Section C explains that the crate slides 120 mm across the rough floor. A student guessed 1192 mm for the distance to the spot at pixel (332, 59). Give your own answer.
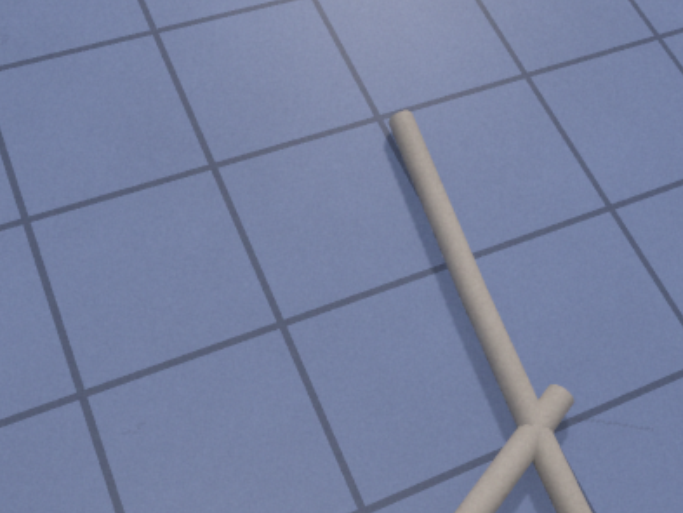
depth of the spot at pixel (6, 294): 177 mm
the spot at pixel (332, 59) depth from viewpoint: 217 mm
